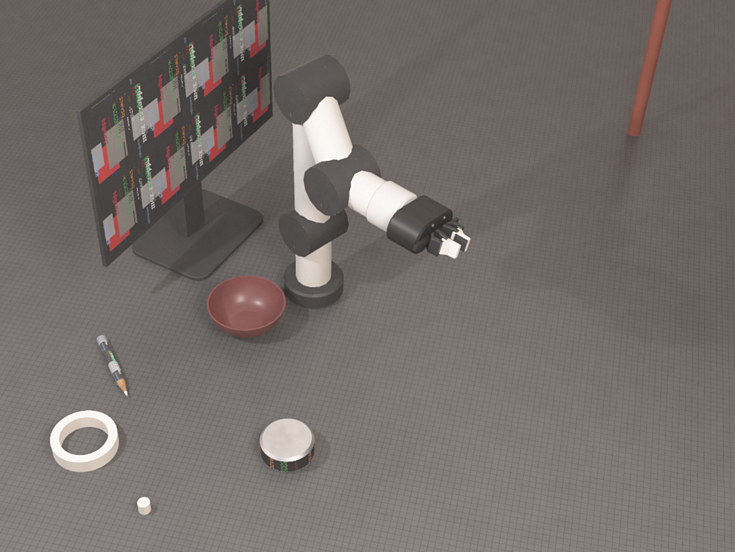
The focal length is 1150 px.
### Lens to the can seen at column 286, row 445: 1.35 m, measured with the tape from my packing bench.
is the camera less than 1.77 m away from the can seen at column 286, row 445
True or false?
True.

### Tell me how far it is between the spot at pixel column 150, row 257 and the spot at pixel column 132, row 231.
I get 0.12 m.

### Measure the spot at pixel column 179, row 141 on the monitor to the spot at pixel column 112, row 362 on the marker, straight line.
Straight line: 0.3 m.

